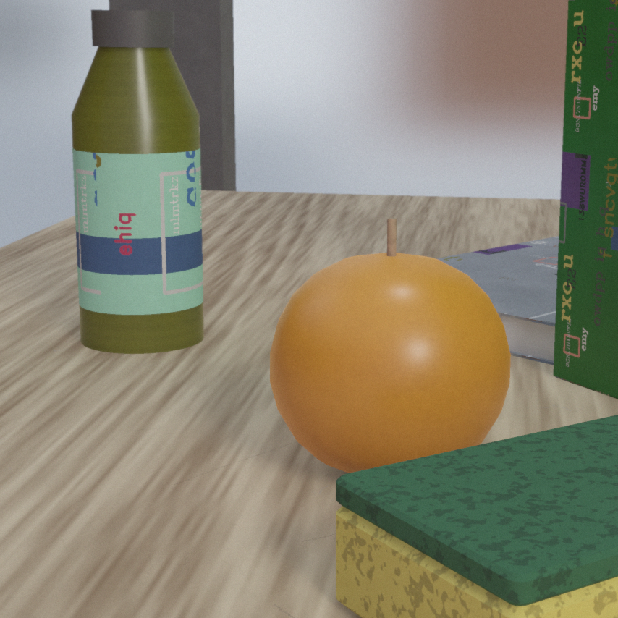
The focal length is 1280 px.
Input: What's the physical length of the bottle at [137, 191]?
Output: Approximately 4.9 inches.
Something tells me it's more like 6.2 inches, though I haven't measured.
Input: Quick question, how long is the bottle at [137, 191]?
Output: Probably 4.9 inches.
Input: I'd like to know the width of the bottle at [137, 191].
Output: roughly 1.8 inches
